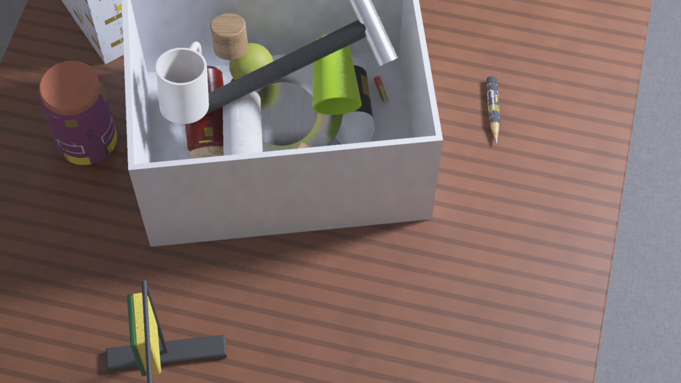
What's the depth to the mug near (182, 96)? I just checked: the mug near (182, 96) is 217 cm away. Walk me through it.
Distance from the camera = 217.0 cm, as given
No estimate is needed, so the answer is 217.0 cm.
